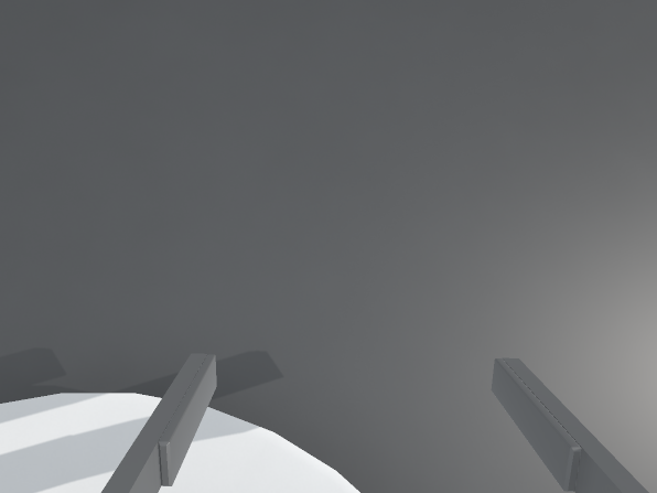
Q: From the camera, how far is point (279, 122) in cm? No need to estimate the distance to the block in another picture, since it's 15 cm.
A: Around 18.4 cm
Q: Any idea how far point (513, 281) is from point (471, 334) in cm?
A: Around 2.8 cm
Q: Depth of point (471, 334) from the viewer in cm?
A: Around 16.8 cm
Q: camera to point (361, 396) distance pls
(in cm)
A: Around 15.8 cm
